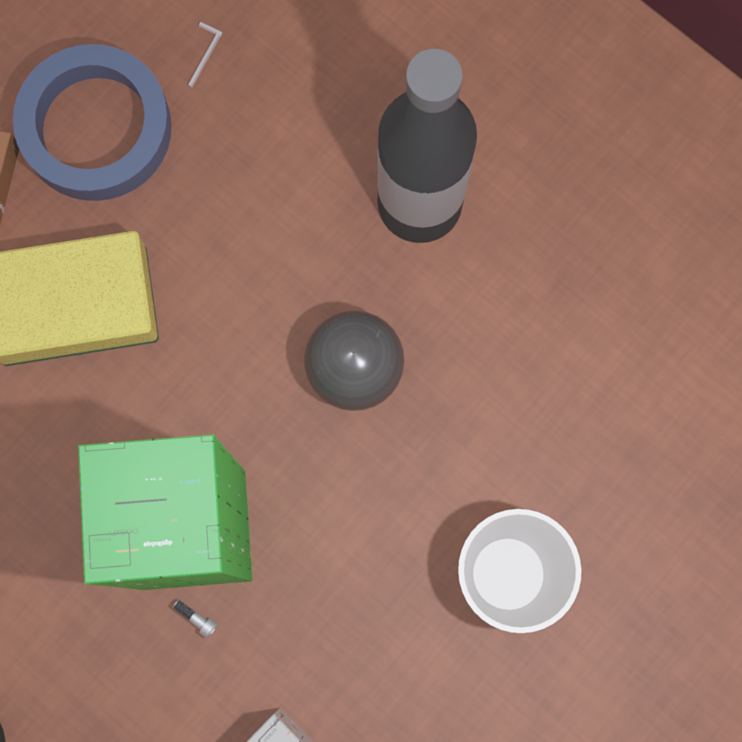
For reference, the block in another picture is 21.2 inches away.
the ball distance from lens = 34.7 inches
